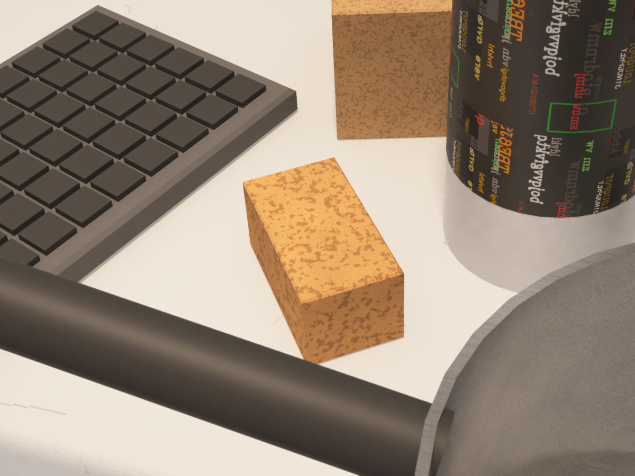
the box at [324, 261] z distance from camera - 37 cm
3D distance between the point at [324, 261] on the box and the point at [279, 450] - 7 cm
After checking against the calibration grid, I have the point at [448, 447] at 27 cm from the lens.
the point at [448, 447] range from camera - 27 cm
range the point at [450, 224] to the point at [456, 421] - 16 cm
